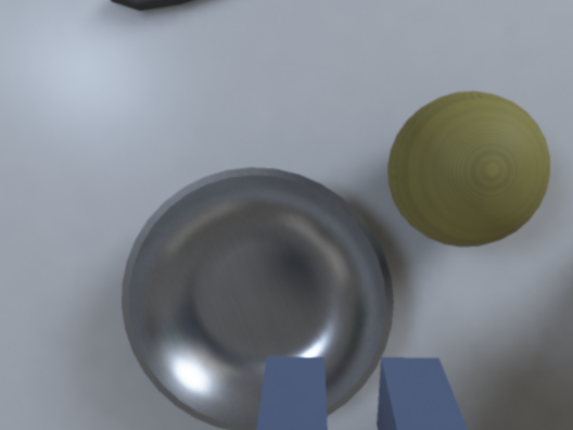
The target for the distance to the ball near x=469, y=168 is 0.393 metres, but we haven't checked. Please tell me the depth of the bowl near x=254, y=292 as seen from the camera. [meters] 0.214 metres.
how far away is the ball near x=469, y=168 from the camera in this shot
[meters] 0.153 metres.
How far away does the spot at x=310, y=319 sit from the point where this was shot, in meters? 0.214 metres.
